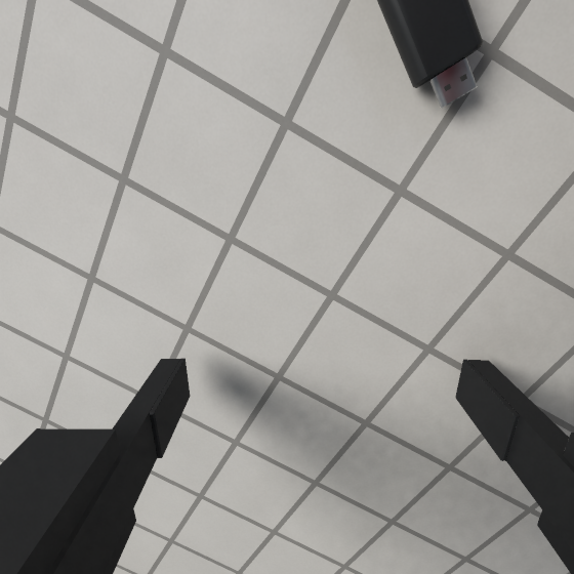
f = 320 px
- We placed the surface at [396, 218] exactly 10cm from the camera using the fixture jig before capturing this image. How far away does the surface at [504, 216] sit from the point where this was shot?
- 9.6cm
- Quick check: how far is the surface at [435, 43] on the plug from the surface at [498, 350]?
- 9.4cm
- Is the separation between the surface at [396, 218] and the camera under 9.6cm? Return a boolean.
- False
